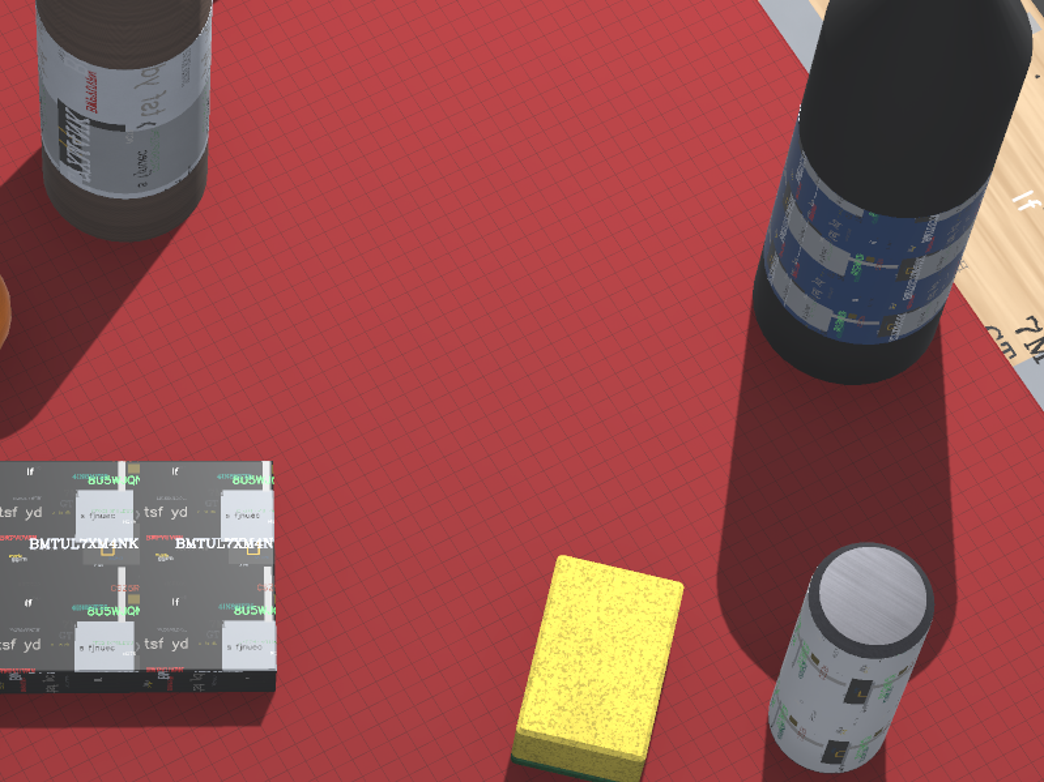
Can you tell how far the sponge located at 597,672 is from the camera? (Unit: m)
I'd say 1.82 meters.
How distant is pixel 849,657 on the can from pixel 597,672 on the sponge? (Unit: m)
Close to 0.13 meters.
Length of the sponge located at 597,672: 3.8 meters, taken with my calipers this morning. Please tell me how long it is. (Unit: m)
About 0.09 meters, going by the photo. Is 3.8 meters a typo?
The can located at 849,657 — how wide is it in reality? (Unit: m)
My estimate is 0.05 meters.
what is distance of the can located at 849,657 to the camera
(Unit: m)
Approximately 1.74 meters.
